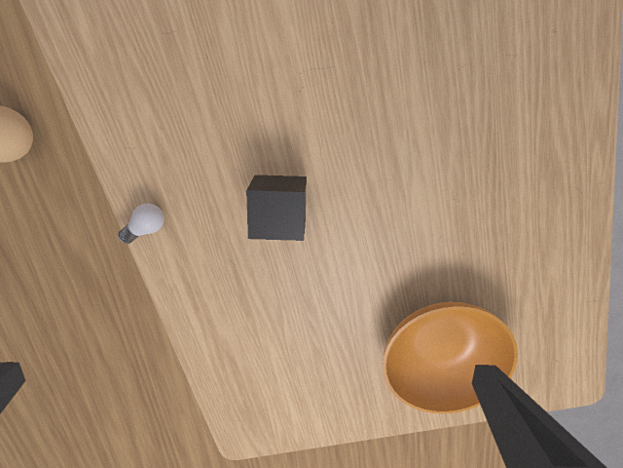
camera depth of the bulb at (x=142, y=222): 34.3 centimeters.
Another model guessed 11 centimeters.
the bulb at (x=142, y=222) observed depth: 34.3 centimeters.
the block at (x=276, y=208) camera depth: 31.7 centimeters.
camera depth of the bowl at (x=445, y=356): 41.8 centimeters.
